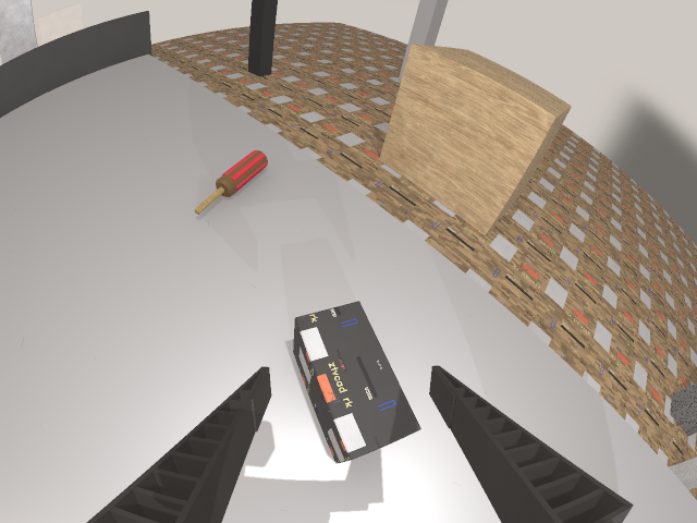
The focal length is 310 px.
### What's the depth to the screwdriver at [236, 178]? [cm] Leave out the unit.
30.5

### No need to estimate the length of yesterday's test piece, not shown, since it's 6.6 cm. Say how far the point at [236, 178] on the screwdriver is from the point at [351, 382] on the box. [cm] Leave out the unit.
24

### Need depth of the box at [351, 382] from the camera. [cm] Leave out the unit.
16.2

